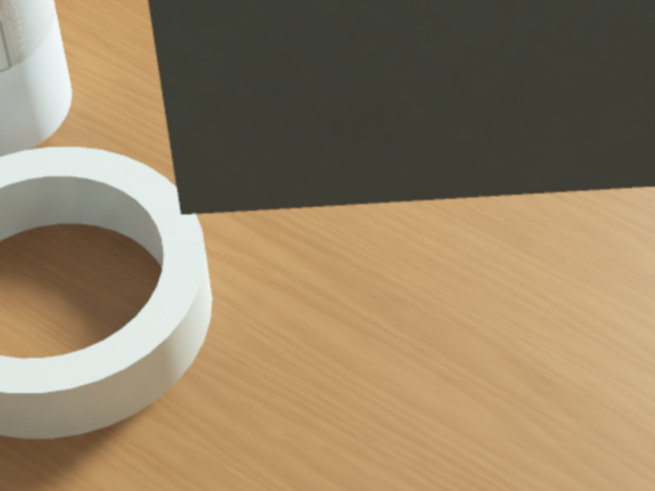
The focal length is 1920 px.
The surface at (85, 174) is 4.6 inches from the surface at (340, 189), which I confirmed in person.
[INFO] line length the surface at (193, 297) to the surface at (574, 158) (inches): 4.4
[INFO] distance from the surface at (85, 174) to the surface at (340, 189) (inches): 4.6
